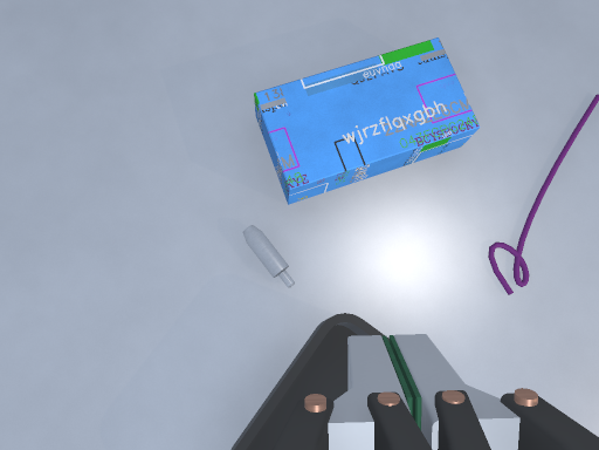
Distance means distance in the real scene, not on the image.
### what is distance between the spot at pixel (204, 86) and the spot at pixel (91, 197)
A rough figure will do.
11 cm or so.

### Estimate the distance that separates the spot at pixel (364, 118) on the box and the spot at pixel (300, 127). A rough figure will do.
About 4 cm, straight-line.

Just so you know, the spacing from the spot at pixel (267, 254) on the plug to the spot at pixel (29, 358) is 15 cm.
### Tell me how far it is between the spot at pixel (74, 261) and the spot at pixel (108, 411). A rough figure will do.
Straight line: 9 cm.

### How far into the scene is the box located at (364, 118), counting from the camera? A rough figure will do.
That's 31 cm.

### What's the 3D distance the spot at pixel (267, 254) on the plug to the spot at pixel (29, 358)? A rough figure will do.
From what you told me, 15 cm.

